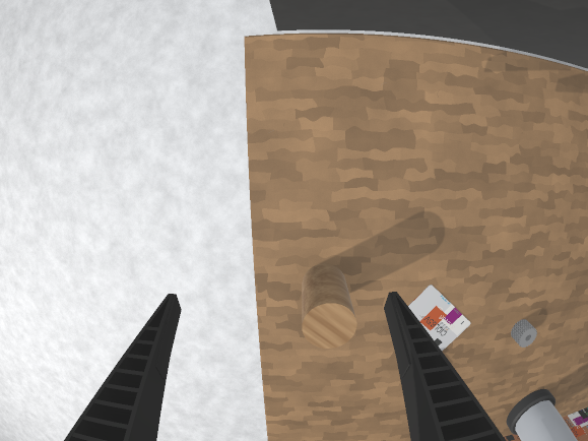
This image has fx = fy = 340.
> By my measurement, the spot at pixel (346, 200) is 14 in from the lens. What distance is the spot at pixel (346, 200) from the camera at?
14 in
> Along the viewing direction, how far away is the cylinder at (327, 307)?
11.3 in
